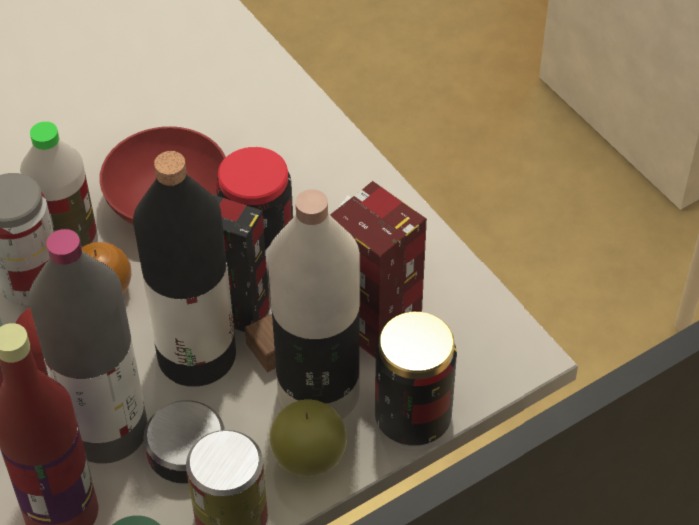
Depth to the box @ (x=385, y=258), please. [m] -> Somewhere near 1.58 m.
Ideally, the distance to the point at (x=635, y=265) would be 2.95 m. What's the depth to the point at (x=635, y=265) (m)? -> About 2.86 m from the camera.
